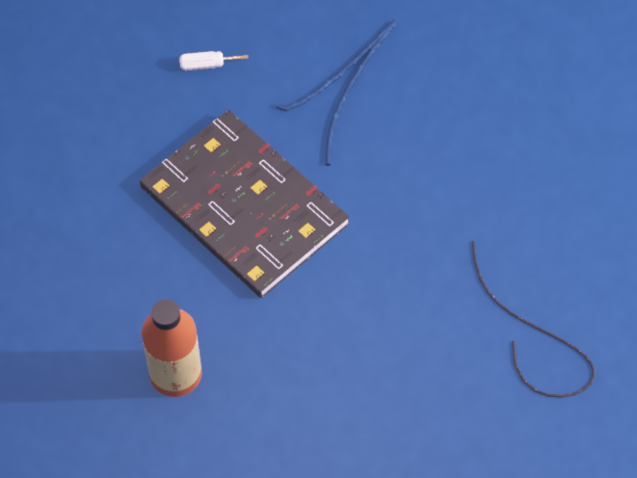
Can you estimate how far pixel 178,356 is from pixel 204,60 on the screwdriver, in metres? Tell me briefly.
Close to 0.44 meters.
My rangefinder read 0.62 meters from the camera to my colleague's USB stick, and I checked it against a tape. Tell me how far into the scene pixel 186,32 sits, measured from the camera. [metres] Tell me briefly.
Maybe 2.49 meters.
